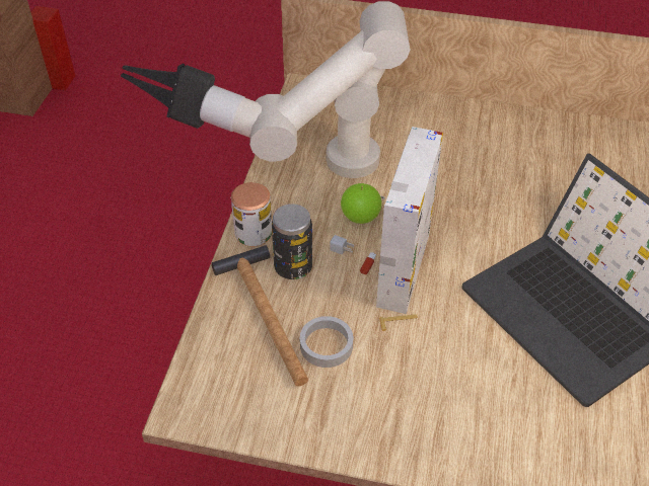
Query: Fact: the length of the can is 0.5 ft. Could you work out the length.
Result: 0.5 ft
